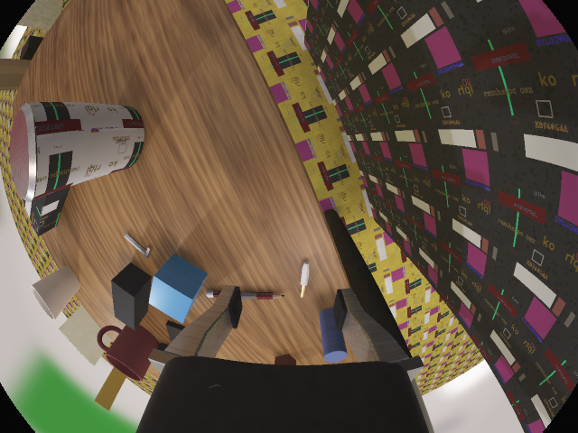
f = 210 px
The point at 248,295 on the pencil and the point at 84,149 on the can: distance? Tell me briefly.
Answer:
20.1 cm
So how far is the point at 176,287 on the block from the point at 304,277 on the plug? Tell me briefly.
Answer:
Looks like 12.3 cm.
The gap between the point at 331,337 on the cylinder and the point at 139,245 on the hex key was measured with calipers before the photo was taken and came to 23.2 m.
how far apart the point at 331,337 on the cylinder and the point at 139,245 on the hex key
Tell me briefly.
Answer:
Roughly 23.2 cm. The 23.2 m figure must have the wrong number or unit.
